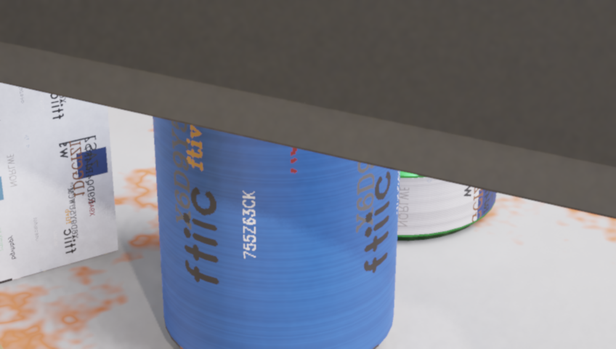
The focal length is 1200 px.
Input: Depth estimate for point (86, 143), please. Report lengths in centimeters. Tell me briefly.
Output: 44.6 cm from the camera.
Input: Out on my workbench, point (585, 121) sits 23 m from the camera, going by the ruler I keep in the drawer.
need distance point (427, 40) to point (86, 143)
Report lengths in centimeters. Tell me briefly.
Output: About 23.3 cm, straight-line.
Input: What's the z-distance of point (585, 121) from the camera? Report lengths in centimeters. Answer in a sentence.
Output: That 23 m doesn't fit this picture. I'd estimate 23 cm.
